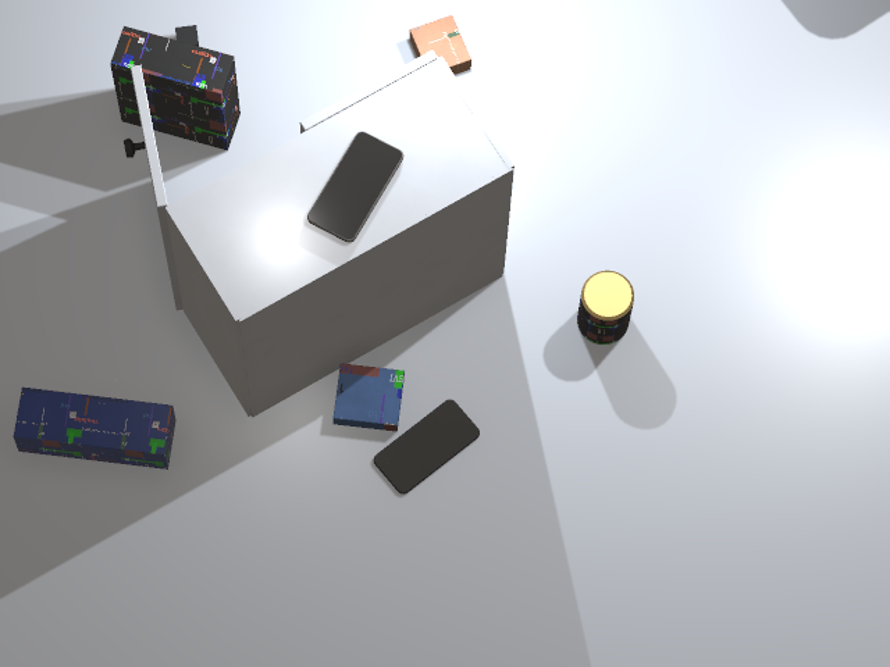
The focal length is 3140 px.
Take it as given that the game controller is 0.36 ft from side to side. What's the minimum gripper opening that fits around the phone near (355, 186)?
approx. 0.2 ft
